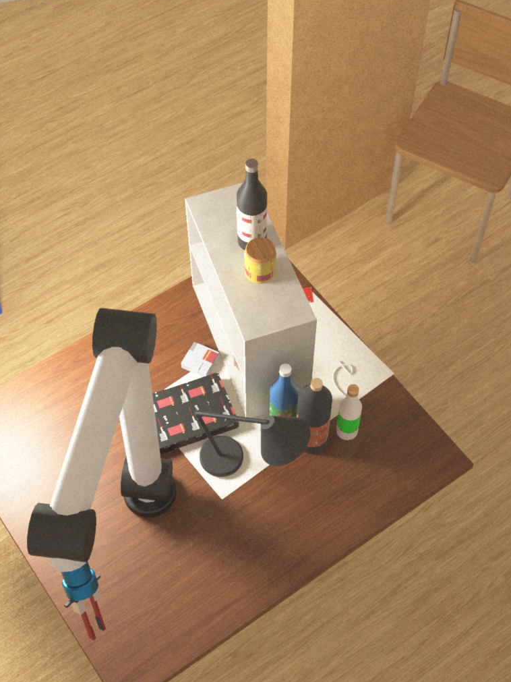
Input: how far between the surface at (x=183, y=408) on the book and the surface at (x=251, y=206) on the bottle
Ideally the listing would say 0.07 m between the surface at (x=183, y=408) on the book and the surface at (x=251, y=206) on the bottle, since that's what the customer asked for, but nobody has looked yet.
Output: 0.64 m
